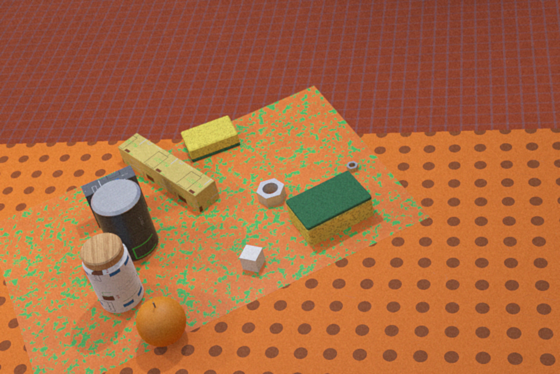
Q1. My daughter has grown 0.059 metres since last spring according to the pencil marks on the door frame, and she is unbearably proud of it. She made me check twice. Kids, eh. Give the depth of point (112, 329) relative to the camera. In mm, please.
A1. 1267 millimetres

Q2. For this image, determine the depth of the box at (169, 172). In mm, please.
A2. 1426 millimetres

